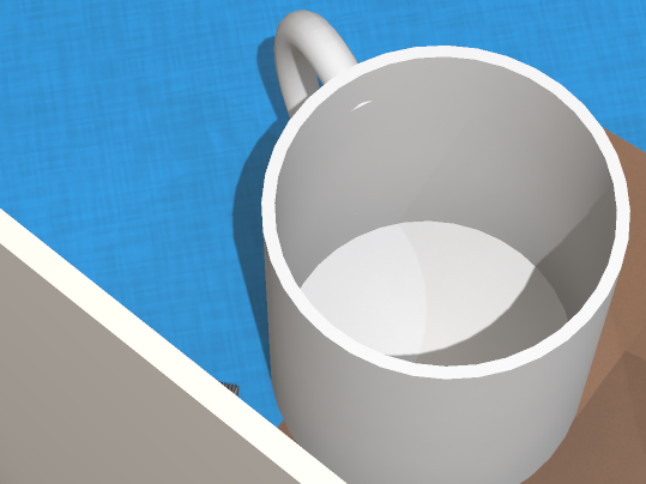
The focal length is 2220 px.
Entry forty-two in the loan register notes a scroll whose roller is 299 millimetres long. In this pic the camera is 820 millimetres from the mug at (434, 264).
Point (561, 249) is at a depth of 785 millimetres.
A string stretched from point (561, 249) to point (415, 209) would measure 61 millimetres.
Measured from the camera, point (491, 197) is 797 millimetres away.
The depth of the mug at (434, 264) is 820 millimetres.
